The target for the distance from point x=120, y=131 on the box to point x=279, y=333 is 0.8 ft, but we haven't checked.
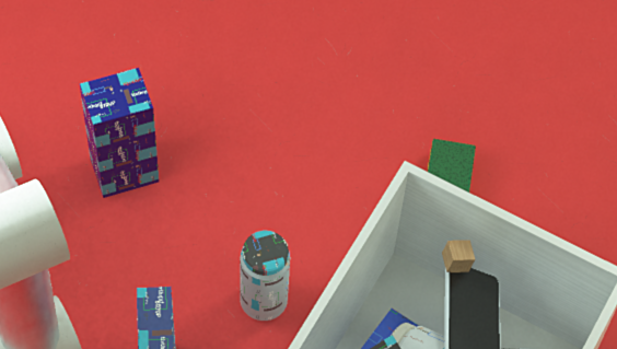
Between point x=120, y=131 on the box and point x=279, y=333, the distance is 1.1 ft.
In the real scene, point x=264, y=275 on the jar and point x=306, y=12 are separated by 1.7 ft, point to point.
